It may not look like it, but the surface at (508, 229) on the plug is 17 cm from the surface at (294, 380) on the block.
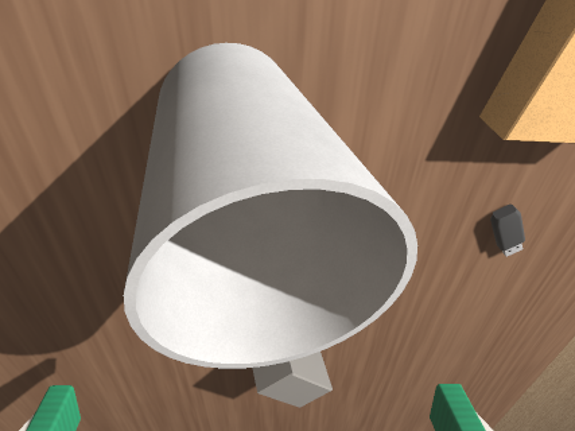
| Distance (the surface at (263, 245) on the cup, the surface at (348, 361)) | 25 cm |
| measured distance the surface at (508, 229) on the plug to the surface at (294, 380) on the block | 17 cm |
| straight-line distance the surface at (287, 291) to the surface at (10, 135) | 13 cm |
